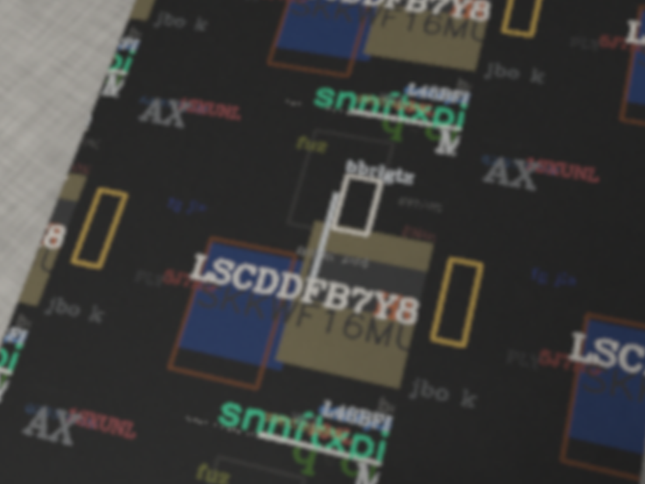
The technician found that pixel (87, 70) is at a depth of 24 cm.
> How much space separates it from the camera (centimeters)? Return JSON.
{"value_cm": 24}
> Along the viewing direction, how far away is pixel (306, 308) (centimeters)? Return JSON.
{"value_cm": 19.2}
